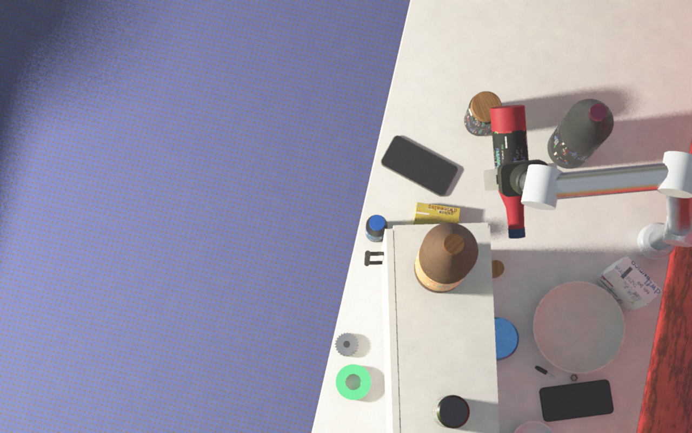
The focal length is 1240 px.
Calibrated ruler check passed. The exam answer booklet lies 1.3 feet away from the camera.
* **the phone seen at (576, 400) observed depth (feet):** 8
